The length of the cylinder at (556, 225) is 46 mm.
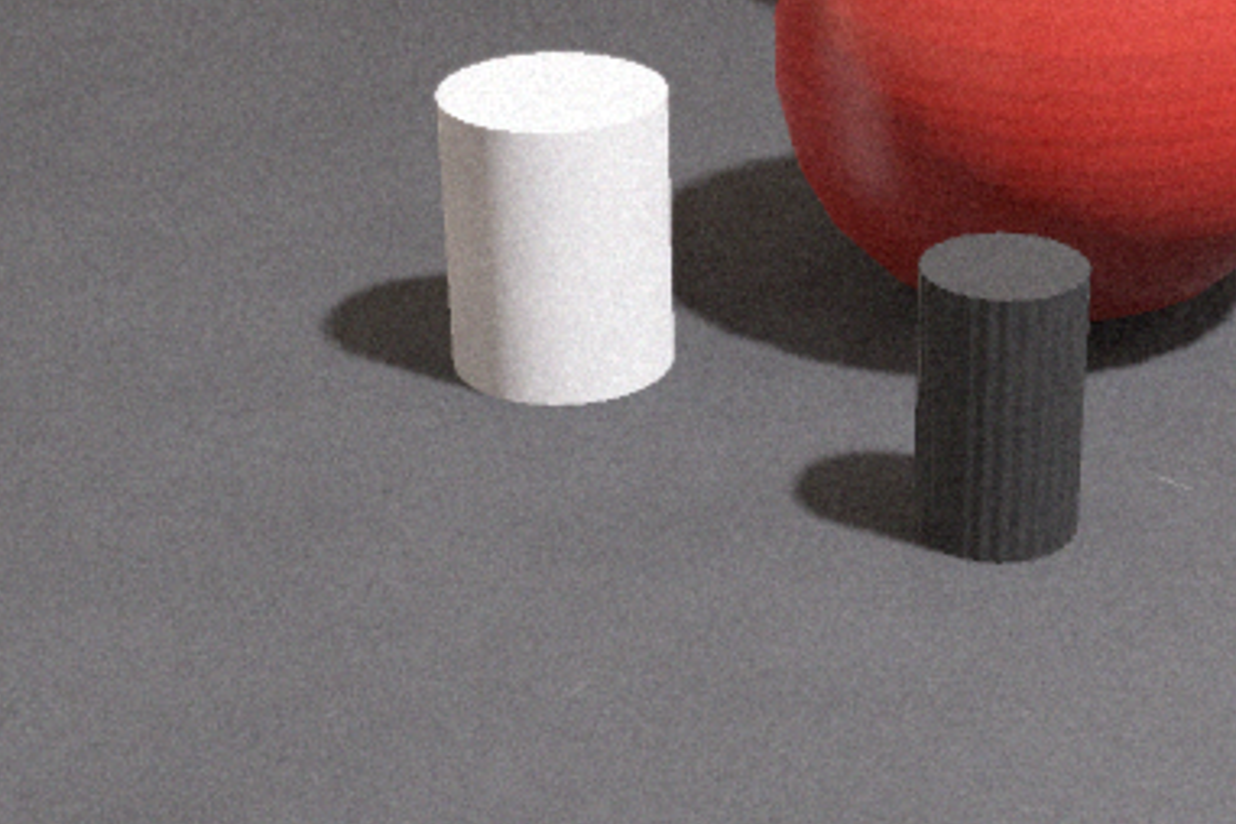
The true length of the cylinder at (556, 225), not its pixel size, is 46 mm.
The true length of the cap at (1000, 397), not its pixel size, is 38 mm.
